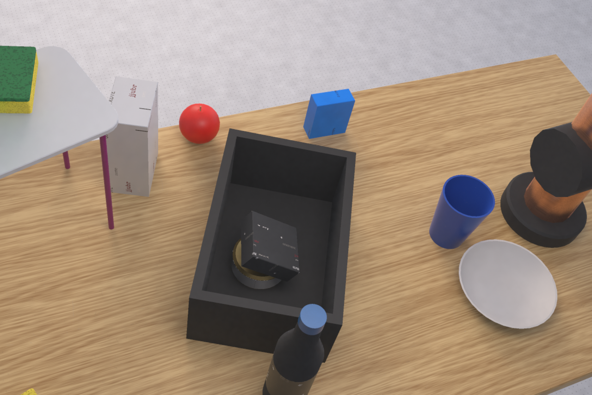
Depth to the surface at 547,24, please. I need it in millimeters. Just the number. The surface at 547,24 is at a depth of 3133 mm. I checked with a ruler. 3133
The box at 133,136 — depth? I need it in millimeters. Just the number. 997
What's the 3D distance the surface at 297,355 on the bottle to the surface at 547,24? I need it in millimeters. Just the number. 2764
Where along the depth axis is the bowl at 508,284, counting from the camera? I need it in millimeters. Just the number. 1114
